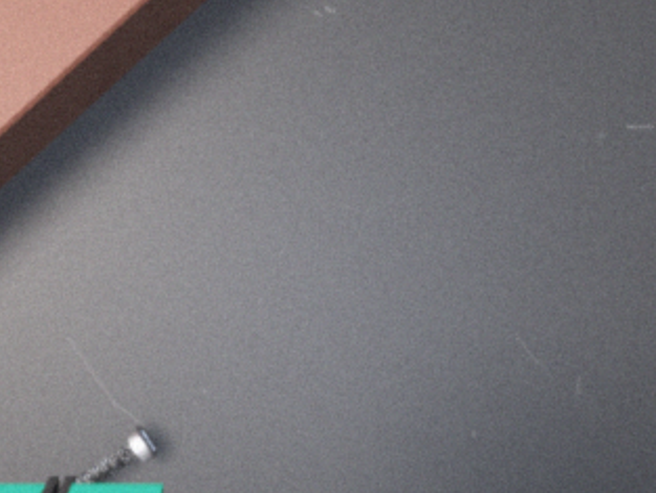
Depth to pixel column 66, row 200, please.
23.9 cm
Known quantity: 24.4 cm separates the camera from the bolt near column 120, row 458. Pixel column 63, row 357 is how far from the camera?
25.1 cm
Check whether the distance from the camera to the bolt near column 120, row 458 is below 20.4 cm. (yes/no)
No
